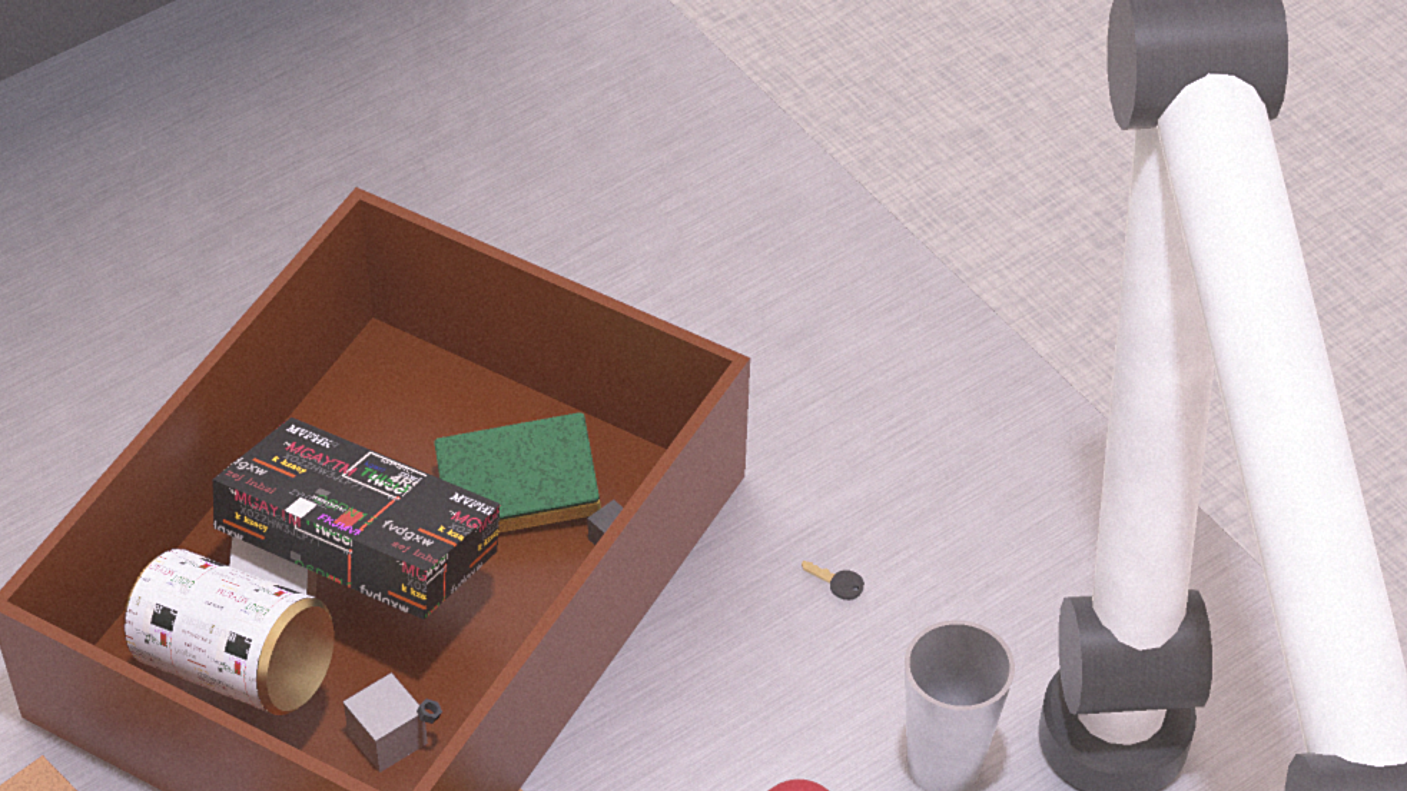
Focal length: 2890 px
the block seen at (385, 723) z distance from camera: 177 cm
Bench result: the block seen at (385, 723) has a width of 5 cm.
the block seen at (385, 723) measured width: 5 cm
